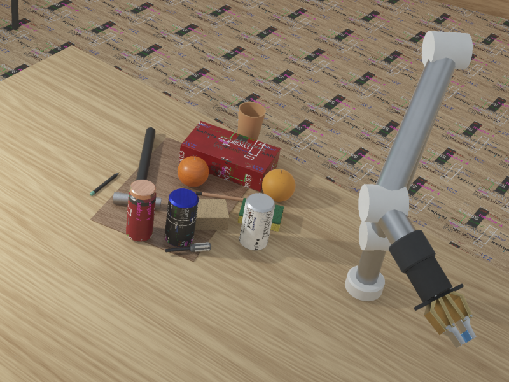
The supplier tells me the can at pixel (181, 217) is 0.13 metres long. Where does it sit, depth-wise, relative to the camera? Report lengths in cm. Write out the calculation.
Actual size ≈ 13.0 cm, as given
Endpoints: (177, 245), (184, 188)
Apparent size = √((184 − 177)² + (245 − 188)²) = 57 px
Focal length ≈ 960 px
Depth = focal length × actual size ÷ apparent size = 960 × 13.0 ÷ 57 = 218.9 cm
